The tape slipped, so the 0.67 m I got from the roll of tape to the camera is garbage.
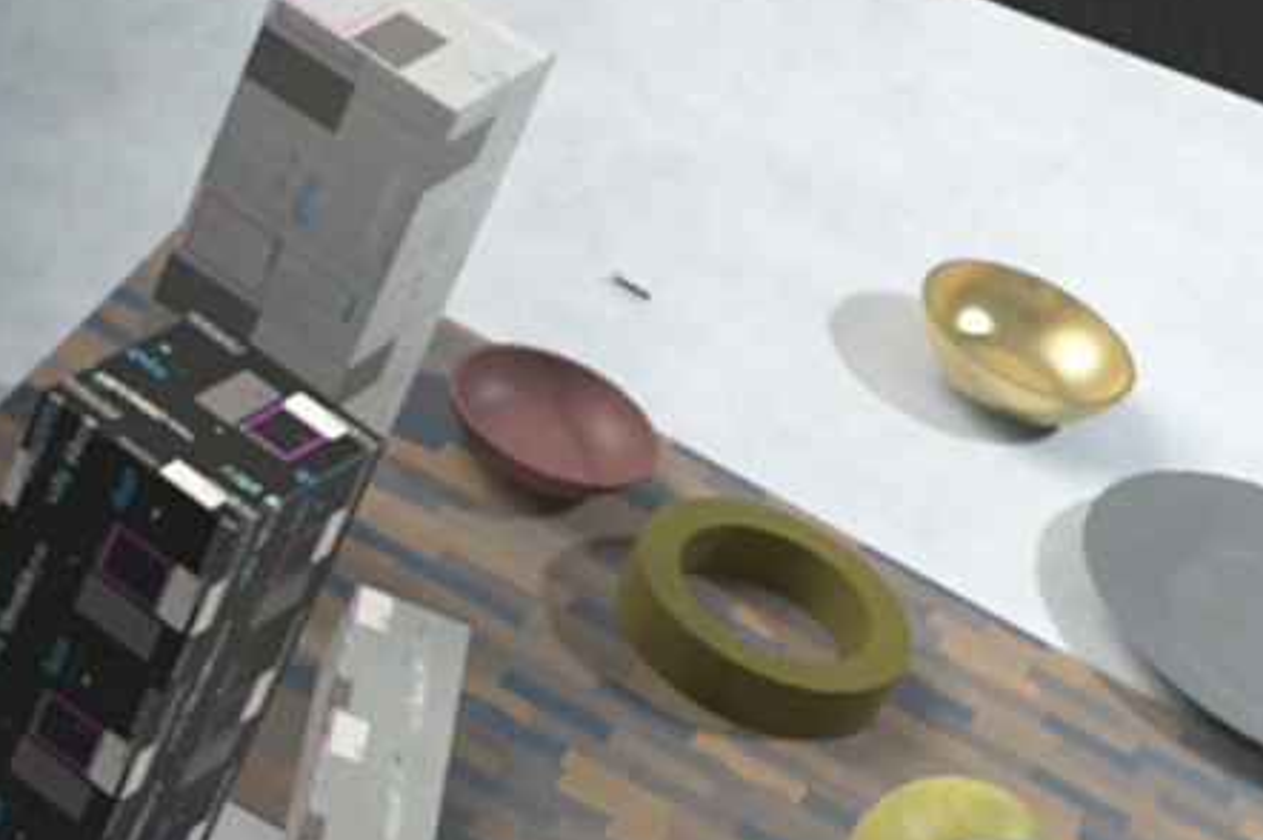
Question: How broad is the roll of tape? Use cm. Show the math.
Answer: Distance ≈ 154.9 cm
Edge pixels: (630, 554), (893, 686)
Span in pixels = √((893 − 630)² + (686 − 554)²) = 294 px
Focal length ≈ 4360 px
Physical span = distance × span in pixels / focal length = 154.9 × 294 / 4360 = 10.4 cm
